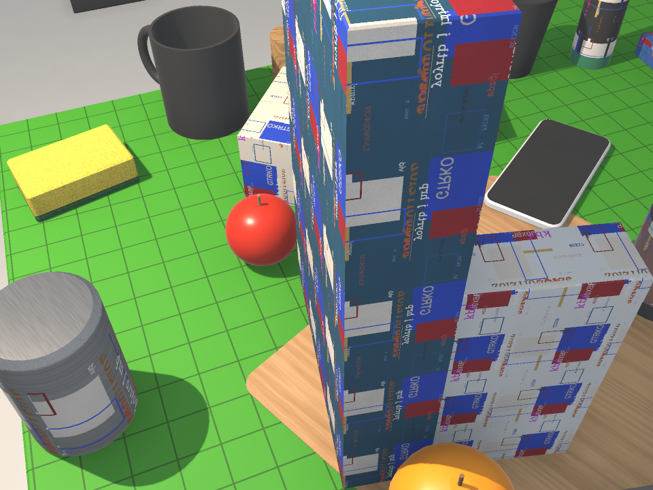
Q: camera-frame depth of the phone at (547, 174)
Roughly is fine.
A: Around 63 cm.
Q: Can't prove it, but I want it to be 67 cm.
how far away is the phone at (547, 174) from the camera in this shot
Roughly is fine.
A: 63 cm or so.
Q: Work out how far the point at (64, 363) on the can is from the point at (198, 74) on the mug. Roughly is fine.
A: Just about 34 cm.
